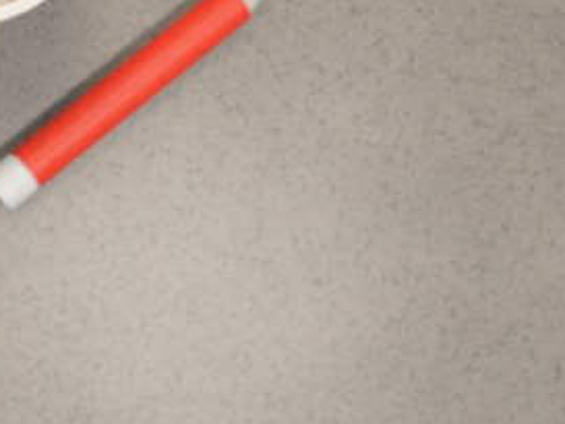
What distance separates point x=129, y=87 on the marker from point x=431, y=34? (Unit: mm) Somewhere around 122 millimeters.
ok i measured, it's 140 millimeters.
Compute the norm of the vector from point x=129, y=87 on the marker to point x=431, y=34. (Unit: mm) Straight line: 140 millimeters.
